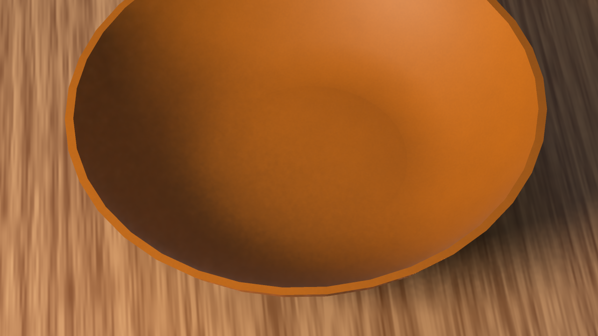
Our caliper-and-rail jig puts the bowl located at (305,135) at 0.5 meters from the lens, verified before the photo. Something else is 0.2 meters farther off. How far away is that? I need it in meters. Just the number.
0.7
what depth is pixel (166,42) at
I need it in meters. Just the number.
0.51
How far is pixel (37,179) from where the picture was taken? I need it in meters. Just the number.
0.5
